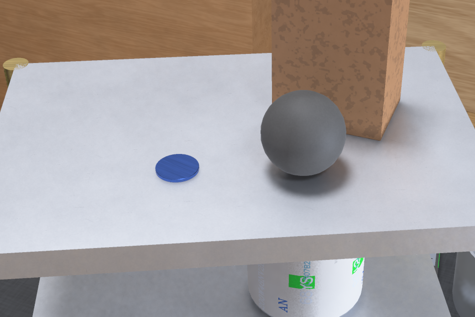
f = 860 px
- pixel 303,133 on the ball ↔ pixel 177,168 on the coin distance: 7.2 cm
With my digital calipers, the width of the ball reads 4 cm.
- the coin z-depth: 42.2 cm
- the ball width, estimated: 4 cm
